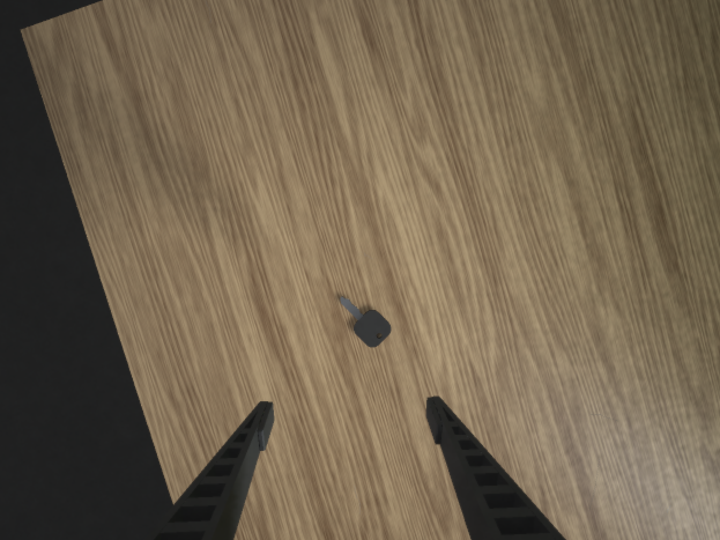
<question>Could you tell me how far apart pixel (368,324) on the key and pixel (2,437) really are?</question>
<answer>1.834 m.</answer>
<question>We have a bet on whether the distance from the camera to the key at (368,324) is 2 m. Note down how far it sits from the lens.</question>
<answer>0.213 m.</answer>
